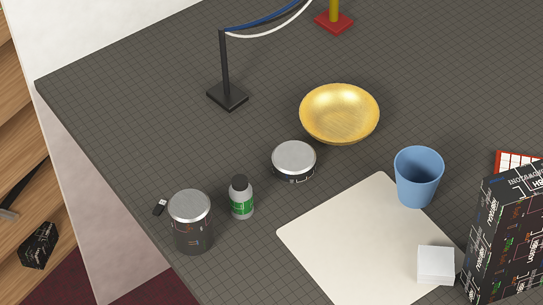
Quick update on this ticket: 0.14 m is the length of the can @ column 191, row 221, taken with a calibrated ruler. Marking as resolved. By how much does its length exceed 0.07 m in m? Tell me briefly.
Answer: That would be 0.07 m.
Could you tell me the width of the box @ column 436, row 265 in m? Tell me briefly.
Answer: 0.07 m wide.
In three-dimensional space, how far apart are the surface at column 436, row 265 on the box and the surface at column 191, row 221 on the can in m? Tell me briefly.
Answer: 0.48 m
